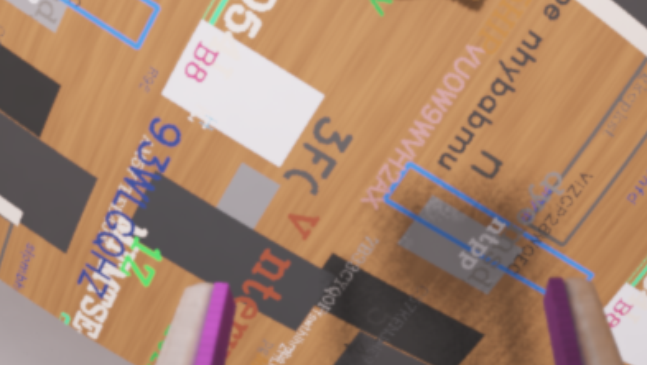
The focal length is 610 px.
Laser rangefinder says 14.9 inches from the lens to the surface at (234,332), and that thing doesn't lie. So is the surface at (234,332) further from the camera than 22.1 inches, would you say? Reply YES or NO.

NO

